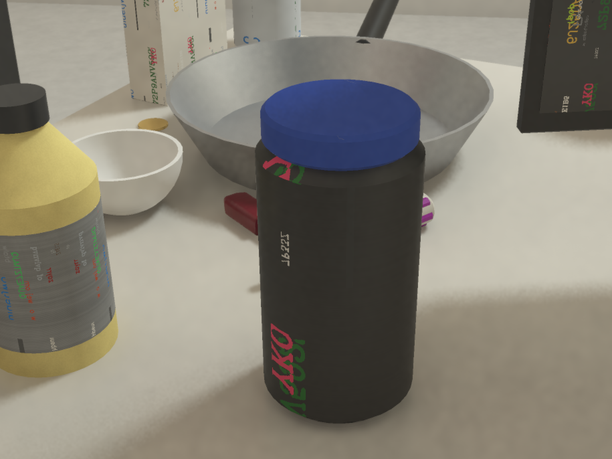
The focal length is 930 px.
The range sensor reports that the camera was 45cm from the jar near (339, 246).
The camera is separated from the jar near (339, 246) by 45cm.
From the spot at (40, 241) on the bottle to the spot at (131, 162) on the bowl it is 27cm.
